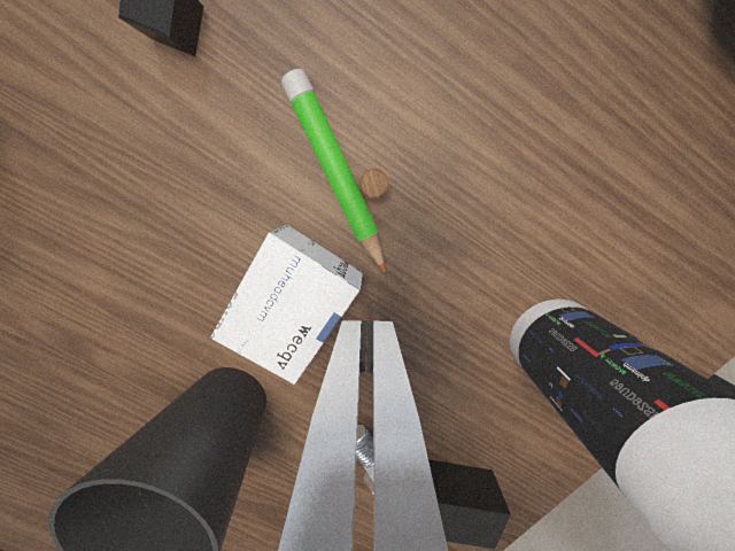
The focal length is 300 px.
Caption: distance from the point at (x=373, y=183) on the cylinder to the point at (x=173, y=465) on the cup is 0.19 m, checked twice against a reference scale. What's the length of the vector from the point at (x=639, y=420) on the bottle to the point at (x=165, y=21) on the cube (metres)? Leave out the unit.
0.297

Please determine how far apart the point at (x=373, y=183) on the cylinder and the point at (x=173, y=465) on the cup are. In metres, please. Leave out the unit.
0.19

